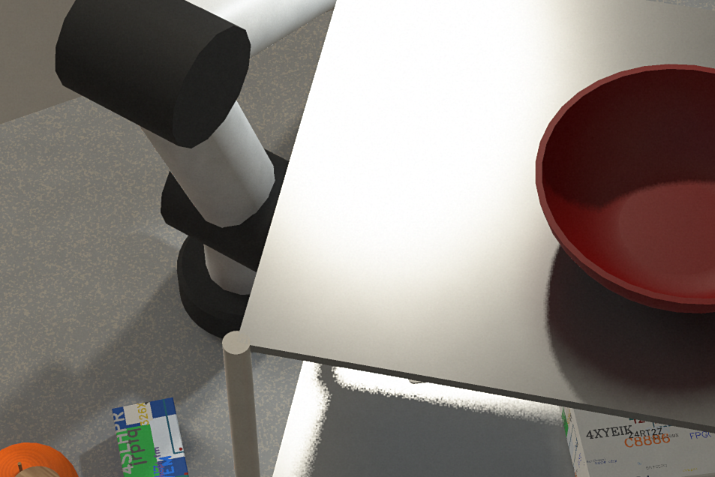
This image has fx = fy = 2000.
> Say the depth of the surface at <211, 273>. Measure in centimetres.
152.3cm
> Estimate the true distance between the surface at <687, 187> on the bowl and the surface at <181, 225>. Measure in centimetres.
62.8cm
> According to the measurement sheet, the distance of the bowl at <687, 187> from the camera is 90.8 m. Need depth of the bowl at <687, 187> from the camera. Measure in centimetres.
That 90.8 m doesn't fit this picture. I'd estimate 90.8cm.
